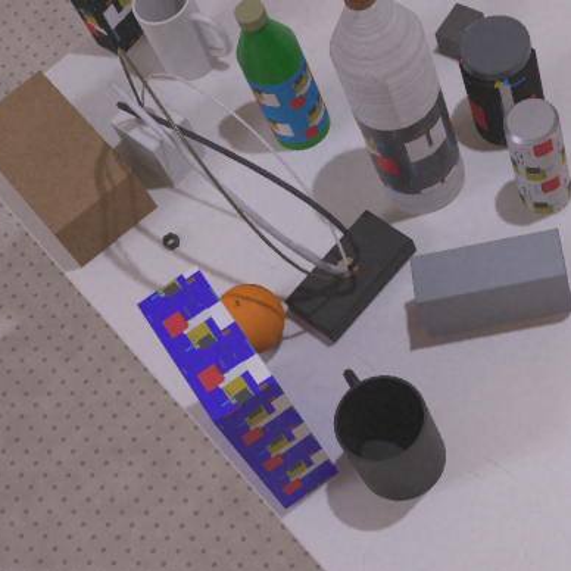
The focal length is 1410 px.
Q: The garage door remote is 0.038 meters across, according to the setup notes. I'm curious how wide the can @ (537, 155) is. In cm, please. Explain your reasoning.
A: Distance from the camera ≈ 134.8 cm
Opposite edges: (513, 162), (564, 150)
Apparent size = √((564 − 513)² + (162 − 150)²) = 52 px
Physical size = distance from the camera × apparent size ÷ focal length = 134.8 × 52 ÷ 1410 = 5.0 cm
